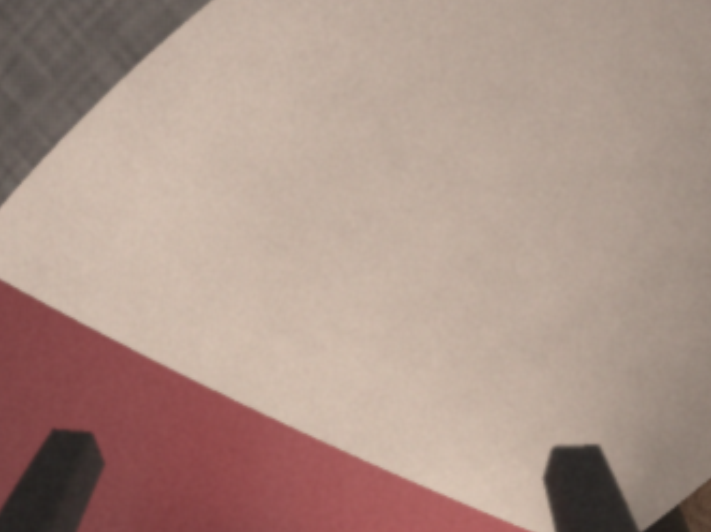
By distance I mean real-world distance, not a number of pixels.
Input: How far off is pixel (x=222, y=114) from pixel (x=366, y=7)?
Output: About 5.4 cm apart.
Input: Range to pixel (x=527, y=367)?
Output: Roughly 22.7 cm.
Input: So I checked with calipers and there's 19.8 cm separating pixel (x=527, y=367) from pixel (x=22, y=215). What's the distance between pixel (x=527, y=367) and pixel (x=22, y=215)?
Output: I get 19.8 cm.
